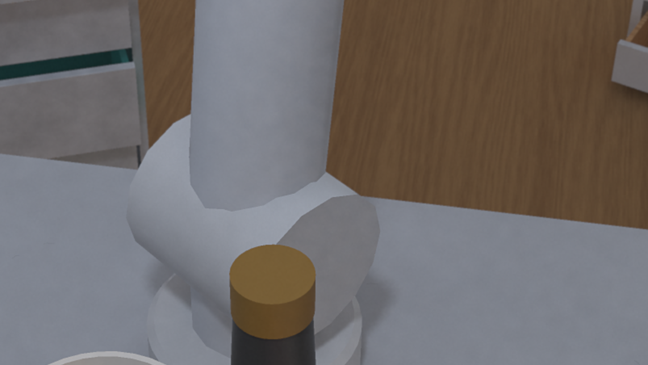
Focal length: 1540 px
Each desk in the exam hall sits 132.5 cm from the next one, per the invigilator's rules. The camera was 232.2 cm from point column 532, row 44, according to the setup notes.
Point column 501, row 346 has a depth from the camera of 77.6 cm.
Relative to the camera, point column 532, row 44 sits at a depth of 232.2 cm.
